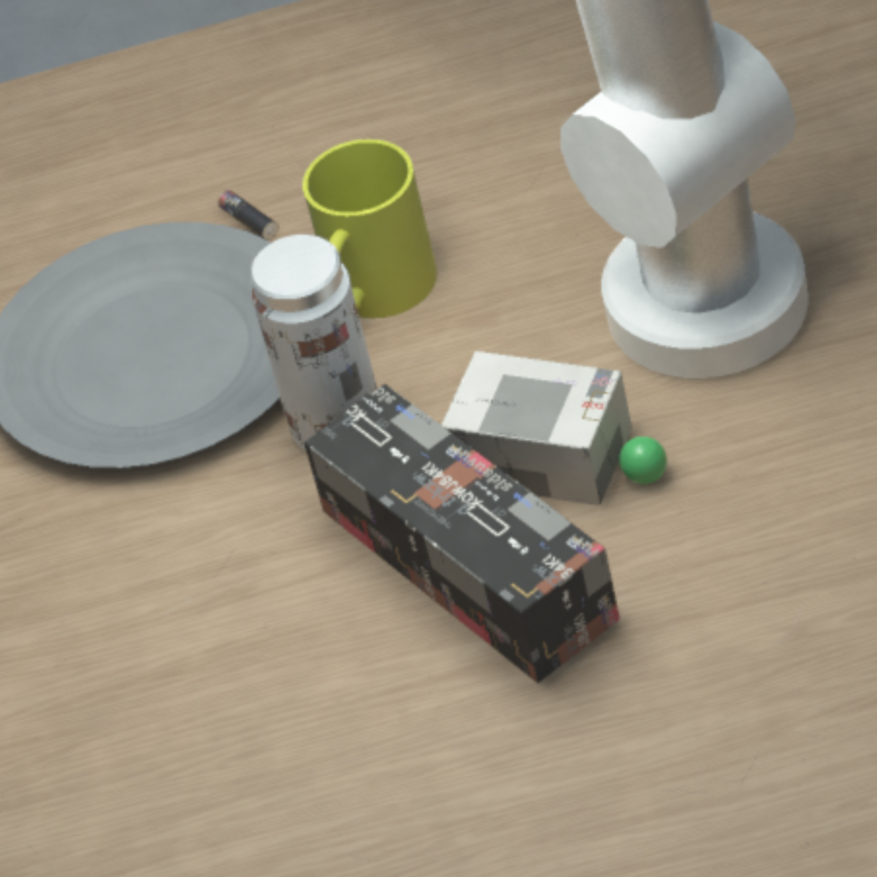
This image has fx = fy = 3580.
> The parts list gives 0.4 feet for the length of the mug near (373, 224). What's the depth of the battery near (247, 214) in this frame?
approximately 8.3 feet
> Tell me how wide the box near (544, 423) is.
approximately 0.4 feet
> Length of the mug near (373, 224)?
0.4 feet
